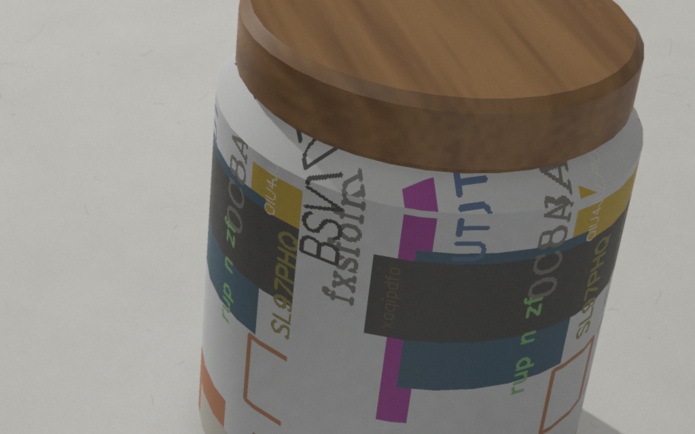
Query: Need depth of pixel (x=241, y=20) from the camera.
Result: 0.273 m.
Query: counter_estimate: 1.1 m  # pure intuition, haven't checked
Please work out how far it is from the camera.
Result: 0.273 m.
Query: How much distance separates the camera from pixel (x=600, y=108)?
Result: 0.261 m.
